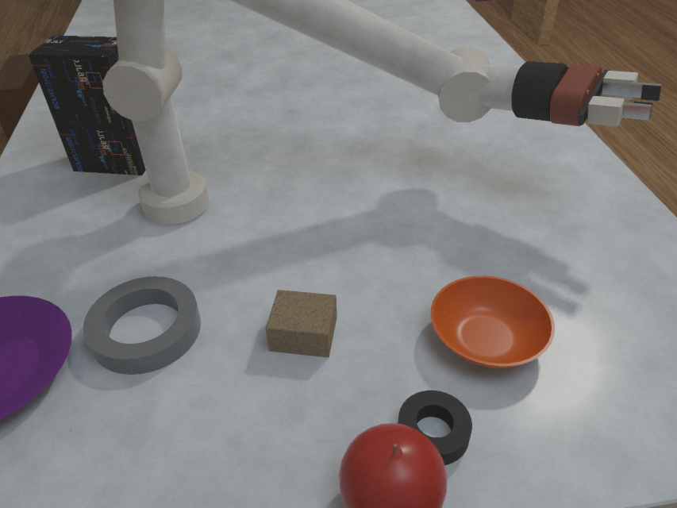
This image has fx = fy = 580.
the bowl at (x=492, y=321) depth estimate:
24 inches
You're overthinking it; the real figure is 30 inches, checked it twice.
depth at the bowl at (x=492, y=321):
30 inches
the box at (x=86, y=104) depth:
38 inches
